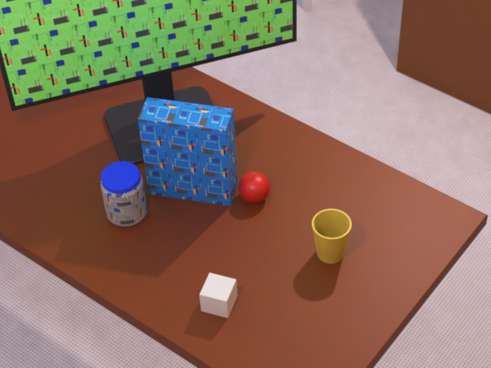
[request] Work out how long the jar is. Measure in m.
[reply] 0.12 m, roughly.
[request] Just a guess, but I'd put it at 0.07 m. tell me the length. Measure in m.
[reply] Roughly 0.12 m.
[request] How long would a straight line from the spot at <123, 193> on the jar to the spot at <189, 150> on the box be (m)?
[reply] The distance is about 0.14 m.
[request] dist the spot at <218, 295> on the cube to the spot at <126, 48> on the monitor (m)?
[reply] Straight line: 0.51 m.
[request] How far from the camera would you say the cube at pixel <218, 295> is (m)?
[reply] Somewhere near 1.82 m.
